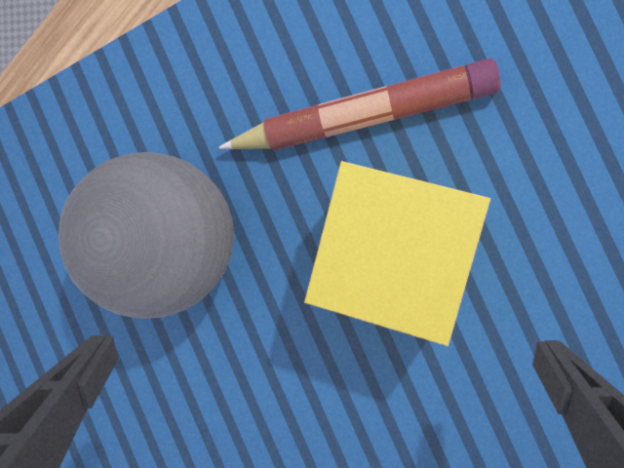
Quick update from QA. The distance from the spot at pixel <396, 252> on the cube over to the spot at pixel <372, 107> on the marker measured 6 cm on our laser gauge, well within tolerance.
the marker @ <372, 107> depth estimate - 19 cm
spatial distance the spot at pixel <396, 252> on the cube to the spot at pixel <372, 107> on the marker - 6 cm
